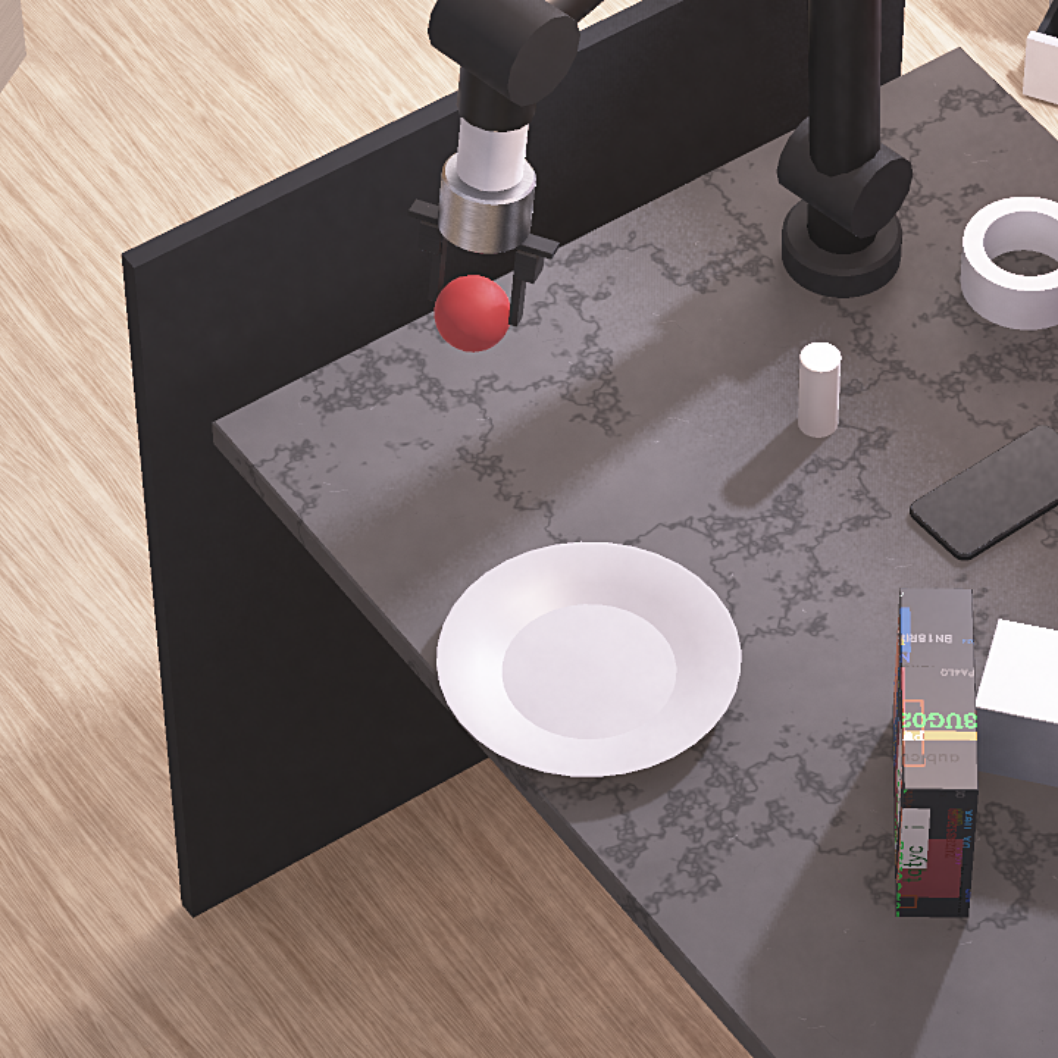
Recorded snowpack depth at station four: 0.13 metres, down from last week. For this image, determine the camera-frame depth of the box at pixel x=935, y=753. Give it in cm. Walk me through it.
Physical size ≈ 25.2 cm
Edge pixels: (932, 587), (938, 915)
Size in the image = sqrt((938 - 932)^2 + (915 - 587)^2) = 328 px
Focal length ≈ 5800 px
Depth = focal length * physical size / size in the image = 5800 * 25.2 / 328 = 445.6 cm
